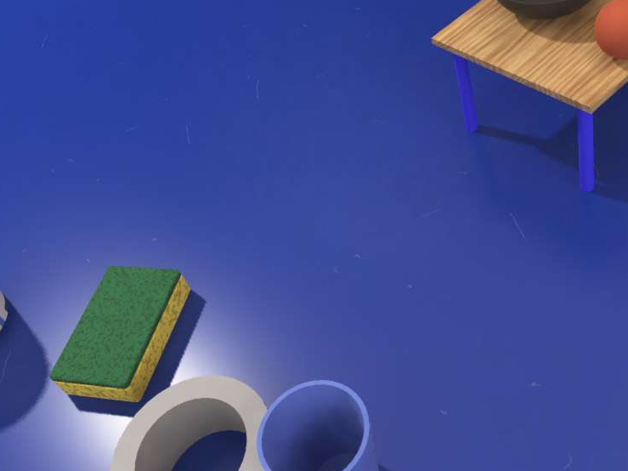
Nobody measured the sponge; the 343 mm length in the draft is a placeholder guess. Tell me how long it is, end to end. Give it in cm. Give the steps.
Distance from the camera ≈ 60.9 cm
Endpoints: (91, 396), (149, 268)
Size in pixels = √((149 - 91)² + (396 - 268)²) = 141 px
Focal length ≈ 760 px
Real size = distance from the camera × size in pixels / focal length = 60.9 × 141 / 760 = 11.3 cm
